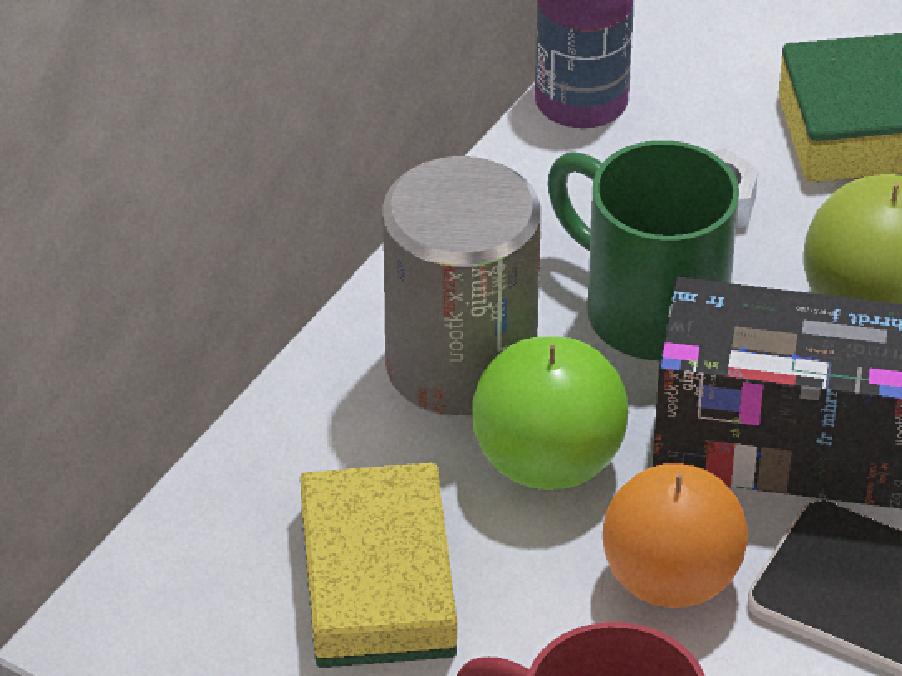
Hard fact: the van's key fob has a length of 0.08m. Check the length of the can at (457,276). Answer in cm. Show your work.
Distance ≈ 157.1 cm
Endpoints: (461, 156), (461, 416)
Span in pixels = 416 - 156 = 260 px
Focal length ≈ 3300 px
True span = distance · span in pixels / focal length = 157.1 · 260 / 3300 = 12.4 cm
